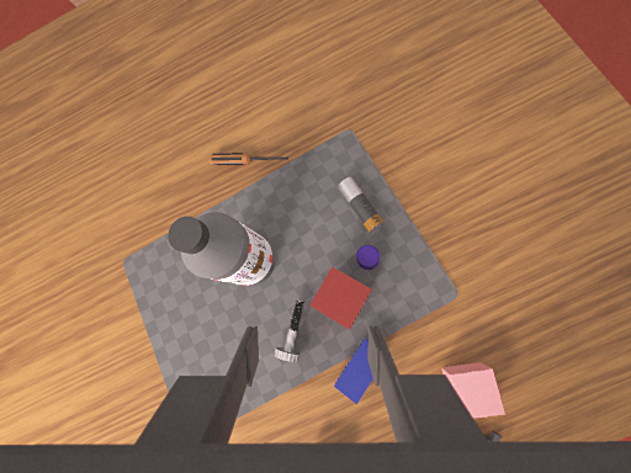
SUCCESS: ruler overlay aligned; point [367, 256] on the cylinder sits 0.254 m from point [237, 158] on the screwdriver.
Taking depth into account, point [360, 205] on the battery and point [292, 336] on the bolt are 0.199 m apart.
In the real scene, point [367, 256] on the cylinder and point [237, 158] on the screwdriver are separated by 0.254 m, point to point.
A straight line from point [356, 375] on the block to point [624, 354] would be 0.315 m long.
